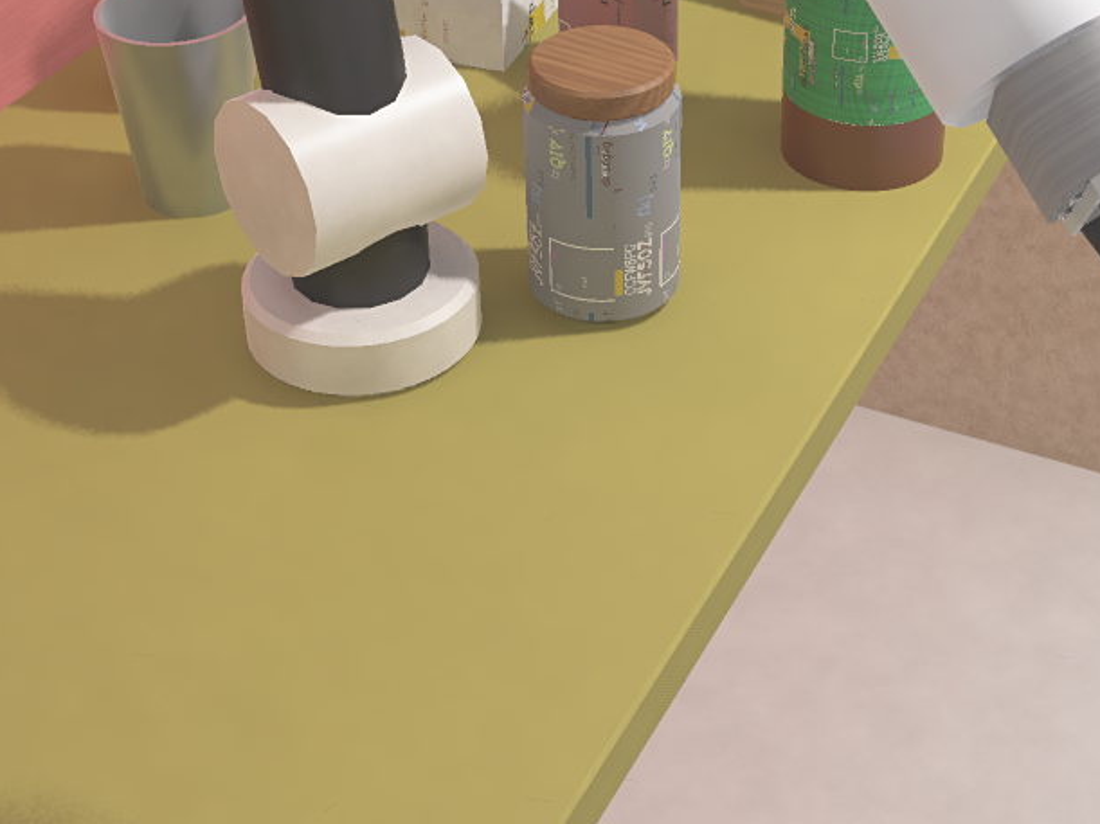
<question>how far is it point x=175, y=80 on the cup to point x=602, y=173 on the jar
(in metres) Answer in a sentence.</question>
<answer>From point x=175, y=80 on the cup to point x=602, y=173 on the jar it is 0.228 m.</answer>
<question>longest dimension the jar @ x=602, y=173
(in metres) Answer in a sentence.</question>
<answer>The longest visible dimension of the jar @ x=602, y=173 is 0.14 m.</answer>
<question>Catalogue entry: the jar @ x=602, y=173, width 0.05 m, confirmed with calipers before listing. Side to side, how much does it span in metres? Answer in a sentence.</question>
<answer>The width across the jar @ x=602, y=173 works out to 0.05 m.</answer>
